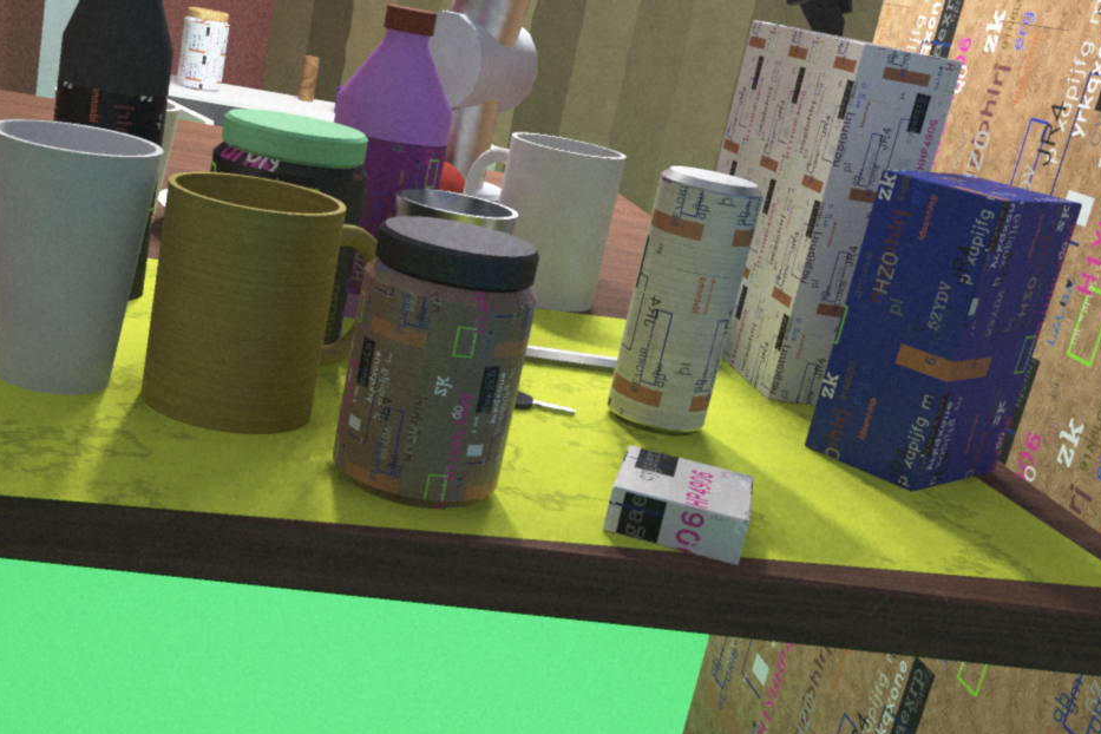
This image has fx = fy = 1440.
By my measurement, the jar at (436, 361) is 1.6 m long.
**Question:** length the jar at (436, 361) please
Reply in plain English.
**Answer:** 1.6 m can't be right. It looks like about 0.119 m.

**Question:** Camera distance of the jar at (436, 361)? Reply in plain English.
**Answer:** That's 0.571 m.

